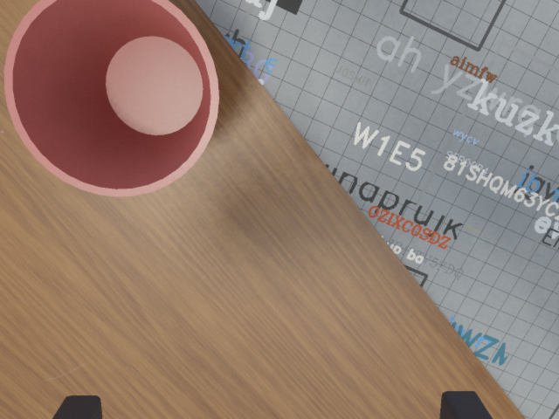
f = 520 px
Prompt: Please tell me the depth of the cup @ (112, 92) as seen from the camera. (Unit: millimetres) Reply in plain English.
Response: Somewhere near 260 millimeters.

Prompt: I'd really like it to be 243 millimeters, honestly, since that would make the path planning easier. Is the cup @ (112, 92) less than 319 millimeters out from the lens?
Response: yep

